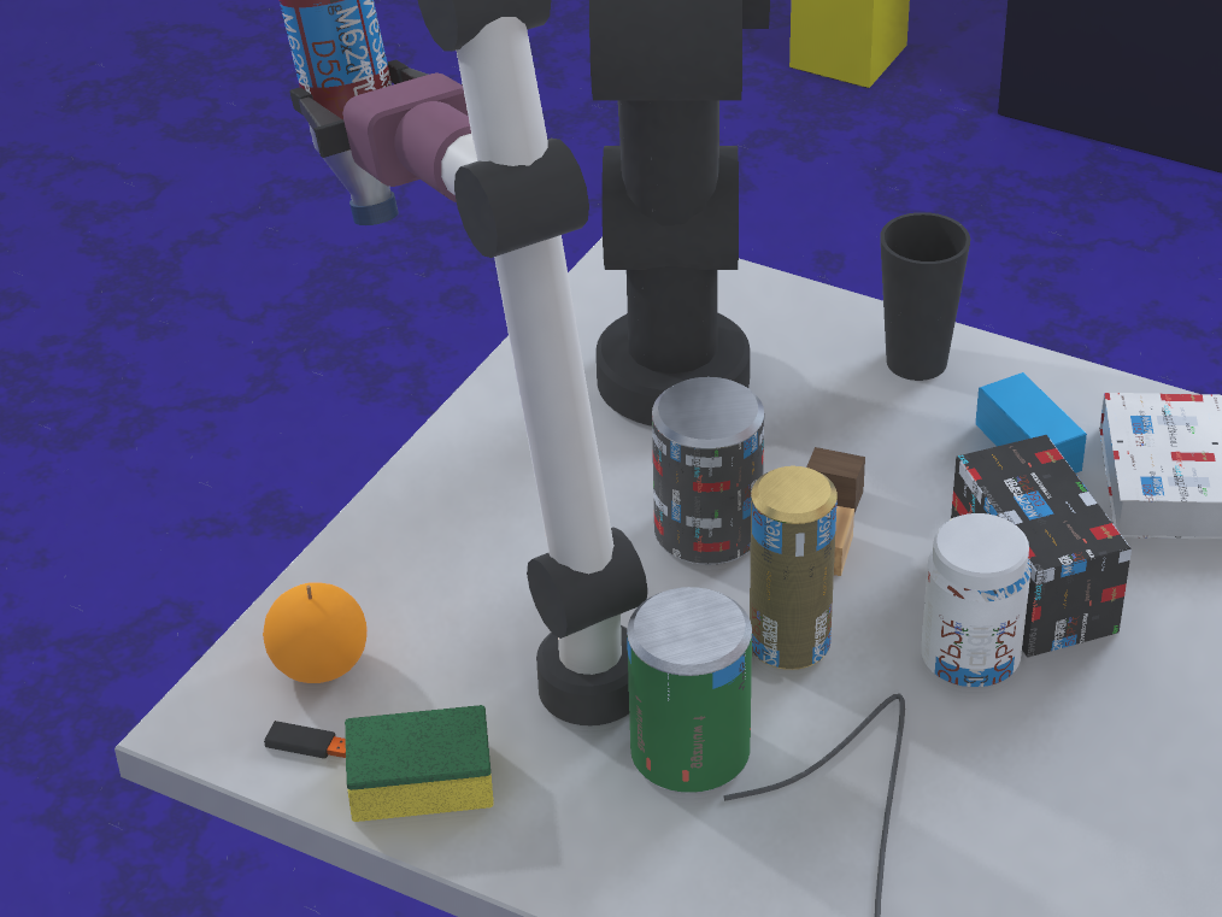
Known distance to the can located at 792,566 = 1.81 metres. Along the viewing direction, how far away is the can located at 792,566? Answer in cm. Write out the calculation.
Distance from the camera = 181.0 cm (your figure)
So the depth is 181.0 cm.
